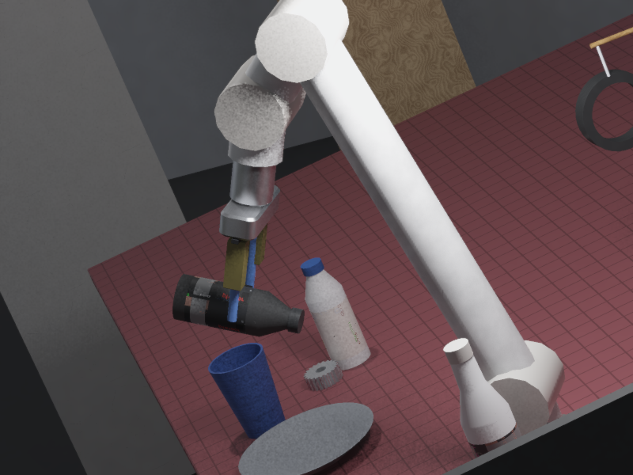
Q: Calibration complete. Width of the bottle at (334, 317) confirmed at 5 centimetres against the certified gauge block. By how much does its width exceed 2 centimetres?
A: It works out to 3 centimetres.
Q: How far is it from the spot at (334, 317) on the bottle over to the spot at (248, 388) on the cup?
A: Measured point to point, the spot at (334, 317) on the bottle and the spot at (248, 388) on the cup are 17 centimetres apart.
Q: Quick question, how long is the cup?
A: The overall length of the cup works out to 11 centimetres.
